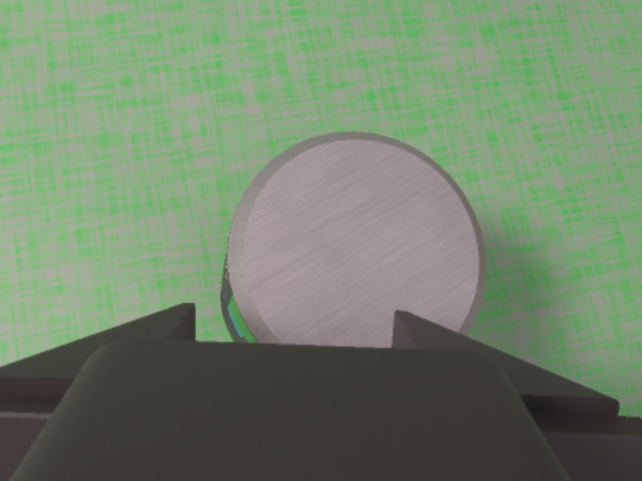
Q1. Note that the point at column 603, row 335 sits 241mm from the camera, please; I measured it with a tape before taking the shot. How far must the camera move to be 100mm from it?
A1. 141mm

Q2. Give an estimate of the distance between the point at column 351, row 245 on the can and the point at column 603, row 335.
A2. ~145mm

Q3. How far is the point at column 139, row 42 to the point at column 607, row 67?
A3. ~189mm

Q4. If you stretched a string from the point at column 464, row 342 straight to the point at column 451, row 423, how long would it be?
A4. ~45mm

